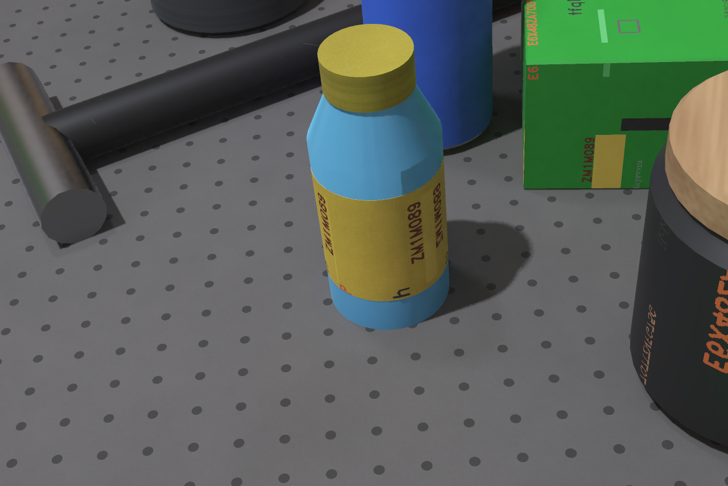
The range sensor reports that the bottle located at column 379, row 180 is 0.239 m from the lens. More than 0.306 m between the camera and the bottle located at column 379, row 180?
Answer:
Nope
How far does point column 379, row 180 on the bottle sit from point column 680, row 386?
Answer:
0.082 m
